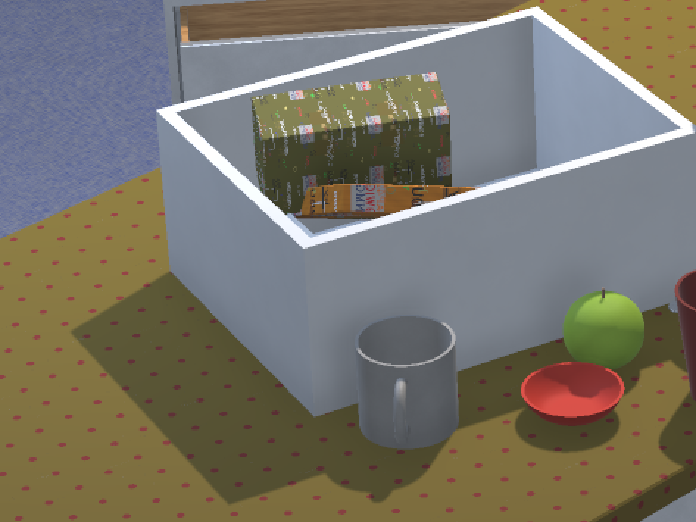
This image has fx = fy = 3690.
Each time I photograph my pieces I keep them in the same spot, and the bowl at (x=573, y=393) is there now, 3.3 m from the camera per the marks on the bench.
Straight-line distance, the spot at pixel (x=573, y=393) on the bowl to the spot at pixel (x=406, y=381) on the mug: 0.18 m.
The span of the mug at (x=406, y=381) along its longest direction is 0.12 m.
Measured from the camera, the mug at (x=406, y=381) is 3.19 m away.
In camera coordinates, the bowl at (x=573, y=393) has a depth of 3.3 m.
